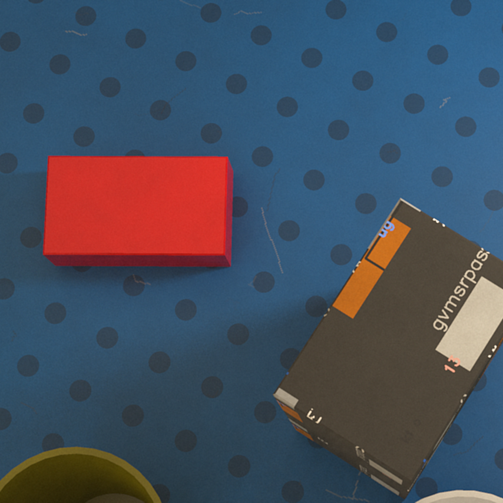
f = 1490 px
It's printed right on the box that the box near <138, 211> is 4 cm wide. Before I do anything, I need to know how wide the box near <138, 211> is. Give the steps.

Physical size ≈ 4.0 cm (your figure)
So the width is 4.0 cm.
